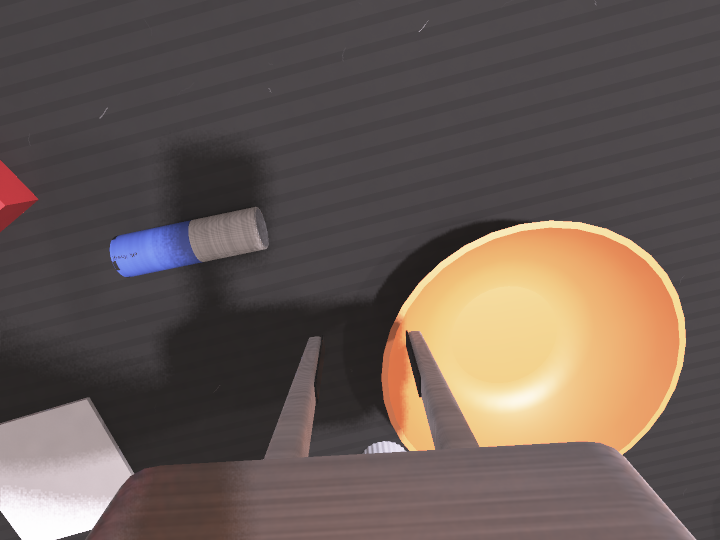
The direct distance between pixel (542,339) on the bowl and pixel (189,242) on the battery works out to 19.3 centimetres.
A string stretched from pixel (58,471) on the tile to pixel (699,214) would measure 39.2 centimetres.
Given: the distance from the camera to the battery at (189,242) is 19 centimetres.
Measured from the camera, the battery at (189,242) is 19 centimetres away.
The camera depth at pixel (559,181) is 20.9 centimetres.
